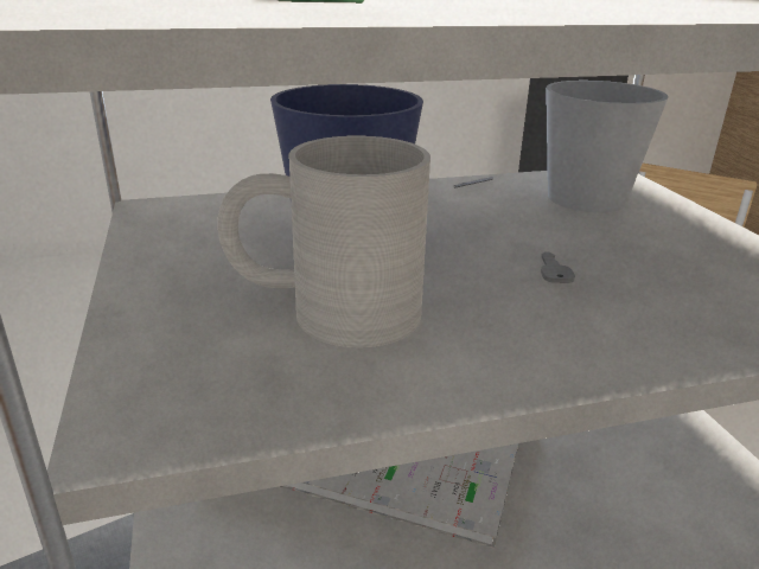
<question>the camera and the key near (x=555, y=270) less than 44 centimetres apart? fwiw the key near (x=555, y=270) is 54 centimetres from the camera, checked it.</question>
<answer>No.</answer>
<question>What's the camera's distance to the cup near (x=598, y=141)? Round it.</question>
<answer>The camera is 63 centimetres from the cup near (x=598, y=141).</answer>
